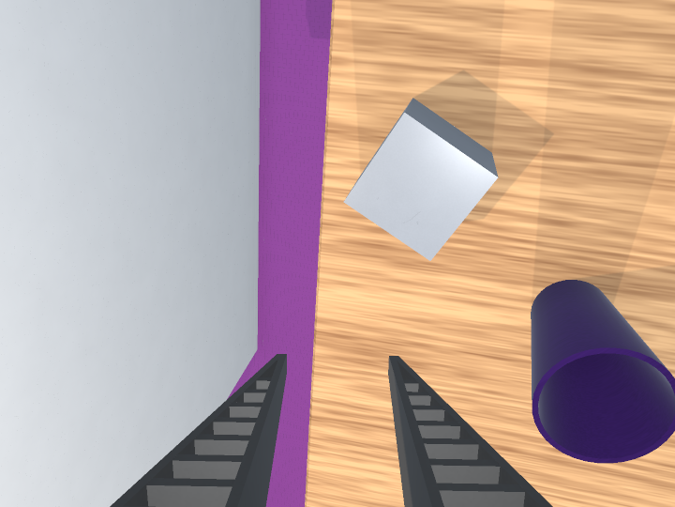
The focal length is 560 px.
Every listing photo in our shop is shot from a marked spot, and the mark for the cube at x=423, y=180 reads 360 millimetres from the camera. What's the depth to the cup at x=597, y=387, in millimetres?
~406 millimetres
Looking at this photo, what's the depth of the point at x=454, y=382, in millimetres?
~495 millimetres
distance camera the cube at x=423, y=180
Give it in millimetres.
360 millimetres
